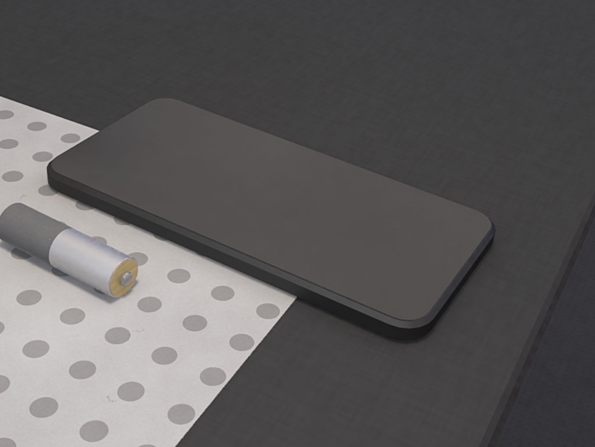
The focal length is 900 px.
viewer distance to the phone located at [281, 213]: 12.8 inches
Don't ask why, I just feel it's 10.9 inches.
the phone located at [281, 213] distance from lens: 12.8 inches
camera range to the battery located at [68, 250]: 11.6 inches
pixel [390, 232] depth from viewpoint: 12.7 inches
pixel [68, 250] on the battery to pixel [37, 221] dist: 0.7 inches
